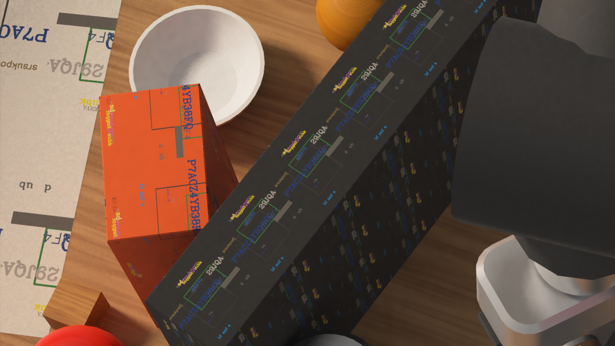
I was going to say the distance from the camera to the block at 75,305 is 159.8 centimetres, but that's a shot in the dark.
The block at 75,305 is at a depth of 143.7 centimetres.
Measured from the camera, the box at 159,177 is 131.2 centimetres away.
